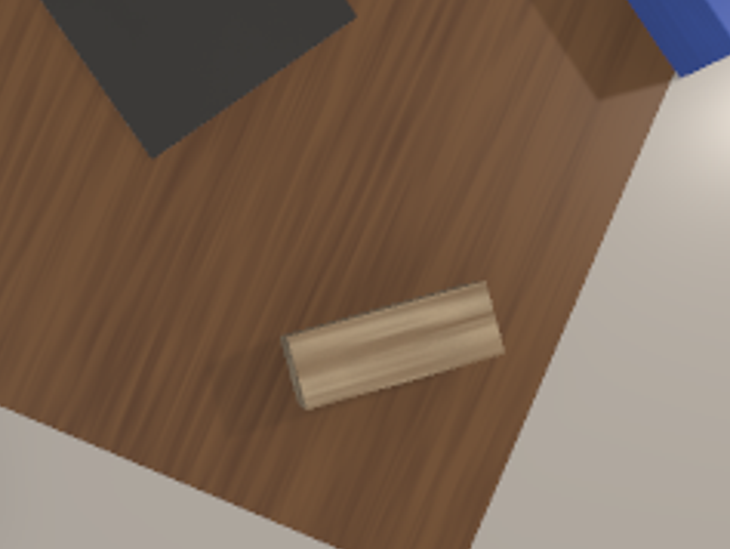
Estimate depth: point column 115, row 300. 37.7 cm
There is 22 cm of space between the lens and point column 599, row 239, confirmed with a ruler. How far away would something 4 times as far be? 88 cm
